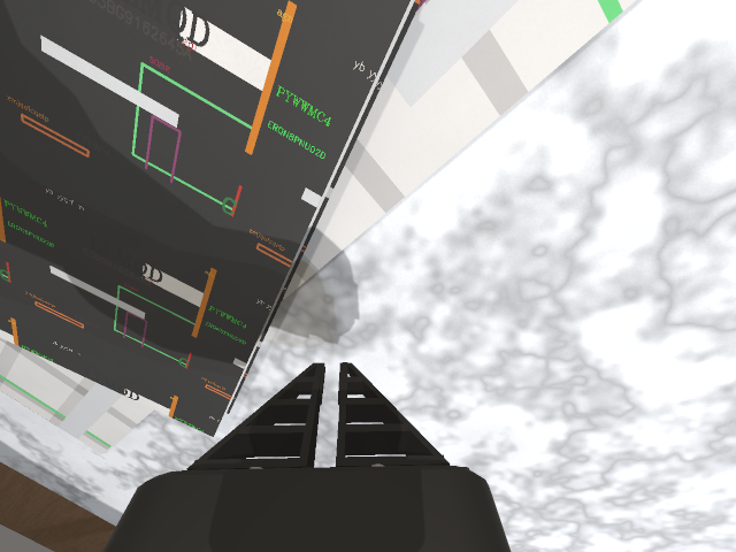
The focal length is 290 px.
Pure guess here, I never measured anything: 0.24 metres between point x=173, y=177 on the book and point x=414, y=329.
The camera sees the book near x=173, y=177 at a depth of 0.098 metres.
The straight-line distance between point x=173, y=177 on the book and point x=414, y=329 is 0.111 metres.
